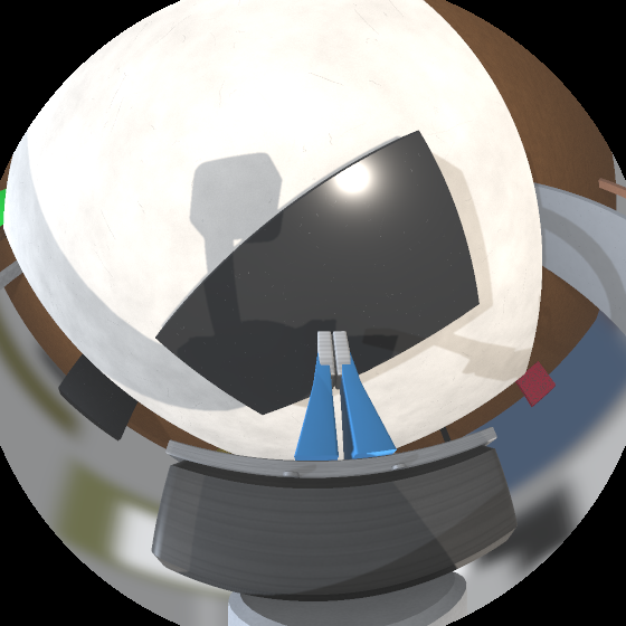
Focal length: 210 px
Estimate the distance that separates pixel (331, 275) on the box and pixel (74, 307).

30 cm or so.

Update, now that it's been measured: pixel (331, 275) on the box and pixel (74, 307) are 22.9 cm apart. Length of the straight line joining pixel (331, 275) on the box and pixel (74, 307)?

According to the information above, 22.9 cm.

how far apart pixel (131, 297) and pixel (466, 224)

It comes to 20.9 cm.

